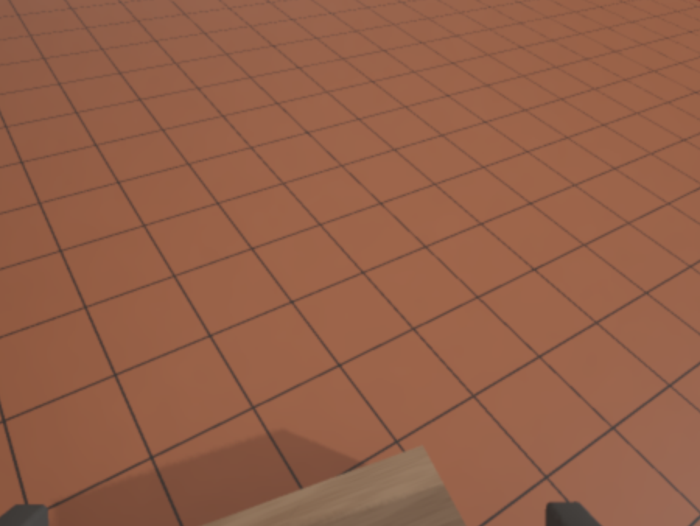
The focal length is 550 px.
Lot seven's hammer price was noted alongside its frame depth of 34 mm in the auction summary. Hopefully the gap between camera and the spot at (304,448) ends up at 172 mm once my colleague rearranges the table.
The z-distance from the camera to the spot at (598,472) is 152 mm.
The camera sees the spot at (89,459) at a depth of 139 mm.
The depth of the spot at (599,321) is 192 mm.
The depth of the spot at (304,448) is 147 mm.
